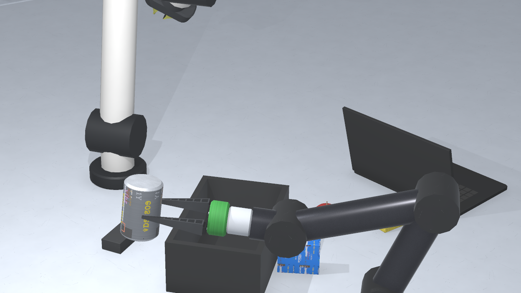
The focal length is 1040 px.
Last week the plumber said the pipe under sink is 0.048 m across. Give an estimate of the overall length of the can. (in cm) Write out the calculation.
Depth: about 195.4 cm
Edge pixels: (138, 241), (144, 174)
Size in the image = sqrt((144 - 138)^2 + (241 - 174)^2) = 67 px
Physical size = depth * size in the image / focal length = 195.4 * 67 / 1040 = 12.6 cm
